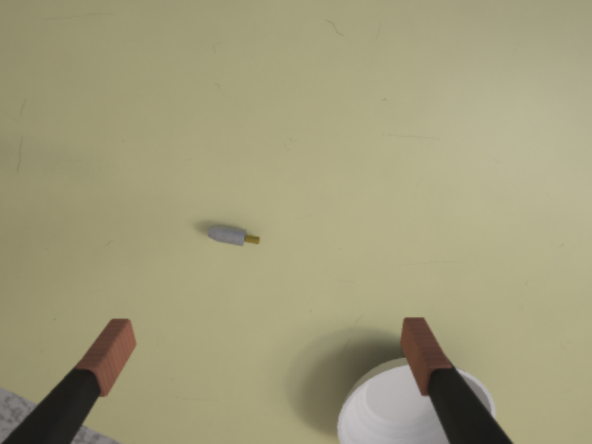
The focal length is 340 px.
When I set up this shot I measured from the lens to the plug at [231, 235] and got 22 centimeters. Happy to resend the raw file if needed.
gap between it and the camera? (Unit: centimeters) 22 cm
